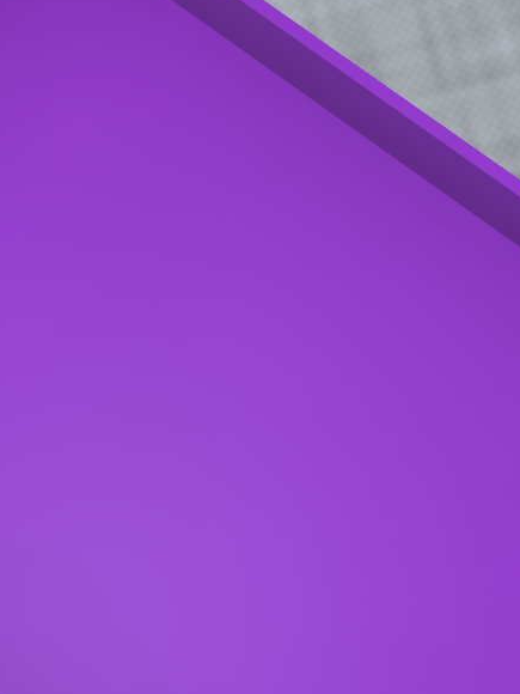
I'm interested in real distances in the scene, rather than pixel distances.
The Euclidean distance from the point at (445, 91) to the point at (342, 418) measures 8.4 cm.
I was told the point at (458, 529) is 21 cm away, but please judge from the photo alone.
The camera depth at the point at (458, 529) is 21.4 cm.
